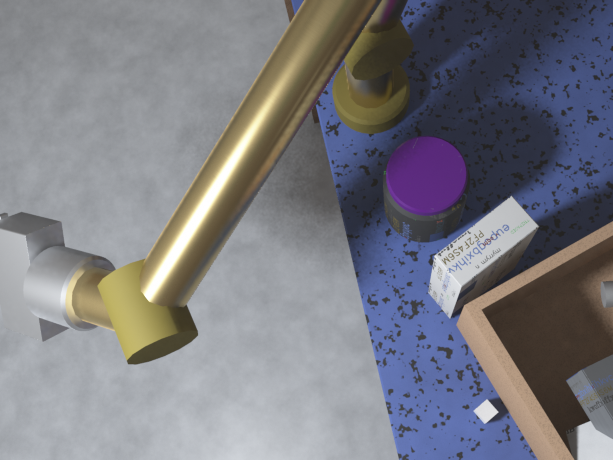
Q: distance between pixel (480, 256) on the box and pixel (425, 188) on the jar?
about 113 millimetres
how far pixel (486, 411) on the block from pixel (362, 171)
about 298 millimetres
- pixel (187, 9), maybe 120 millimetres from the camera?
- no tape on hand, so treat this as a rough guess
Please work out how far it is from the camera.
about 1913 millimetres
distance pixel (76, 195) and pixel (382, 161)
about 1012 millimetres
